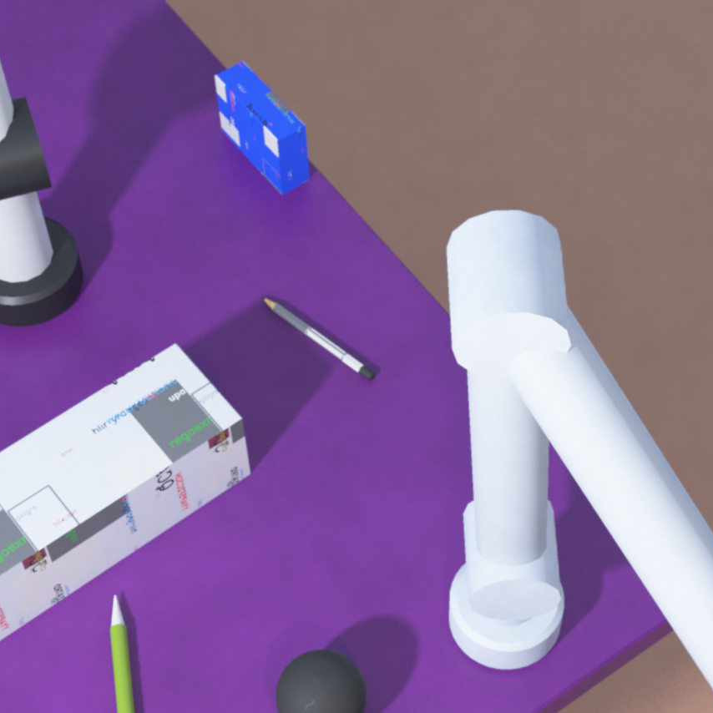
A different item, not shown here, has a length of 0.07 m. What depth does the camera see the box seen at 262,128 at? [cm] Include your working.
True size ≈ 10.4 cm
Endpoints: (215, 76), (308, 176)
Apparent size = √((308 - 215)² + (176 - 76)²) = 137 px
Focal length ≈ 1710 px
Depth = focal length · true size / apparent size = 1710 · 10.4 / 137 = 129.8 cm
